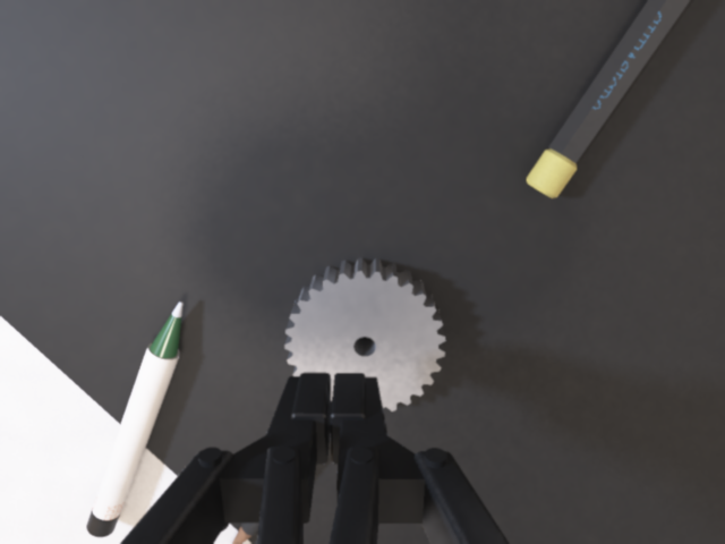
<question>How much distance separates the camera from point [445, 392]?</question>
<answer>20 cm.</answer>
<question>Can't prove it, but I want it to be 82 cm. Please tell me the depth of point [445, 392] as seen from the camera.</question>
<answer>20 cm.</answer>
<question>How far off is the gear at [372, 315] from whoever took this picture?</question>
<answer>17.6 cm.</answer>
